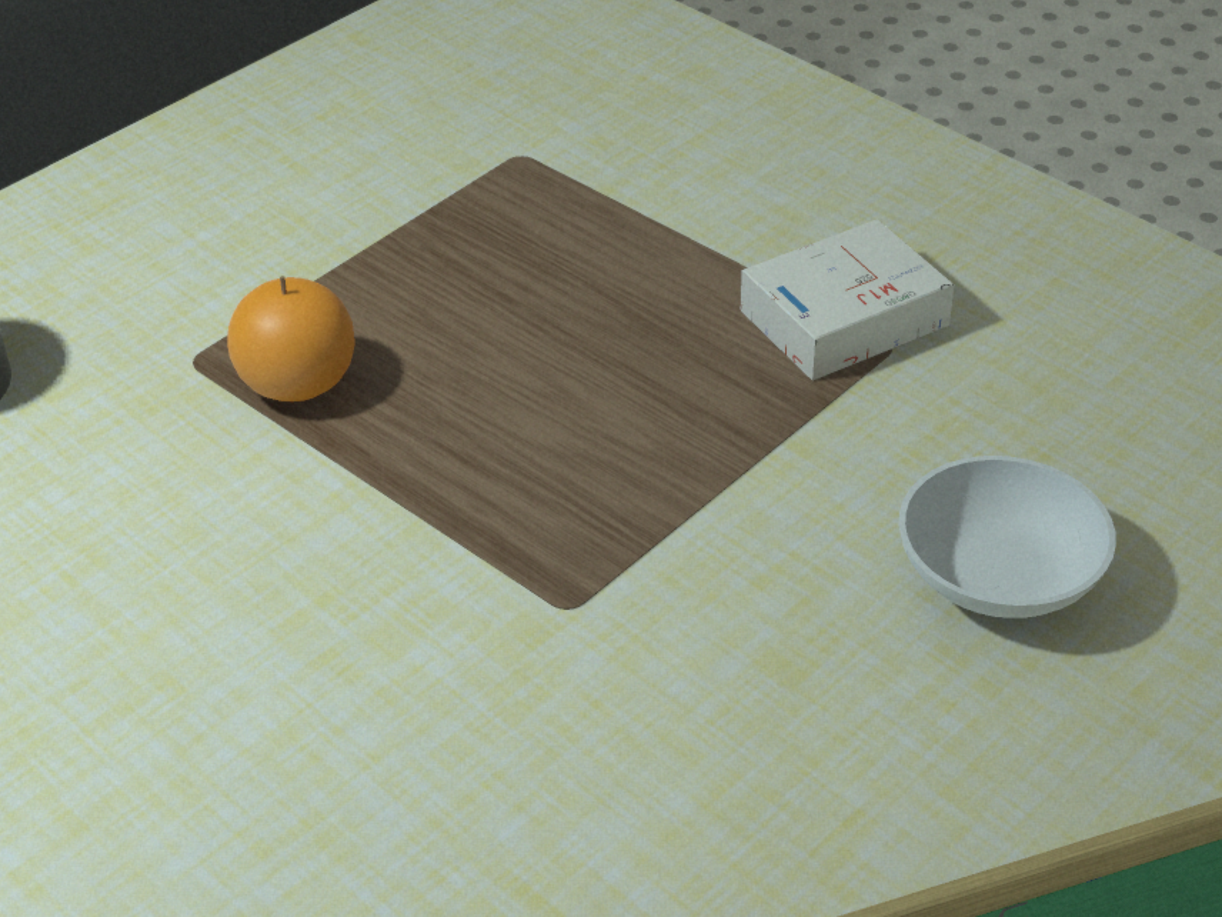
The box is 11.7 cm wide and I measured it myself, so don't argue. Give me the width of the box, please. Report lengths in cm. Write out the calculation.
Real size = 11.7 cm (given)
So the width is 11.7 cm.
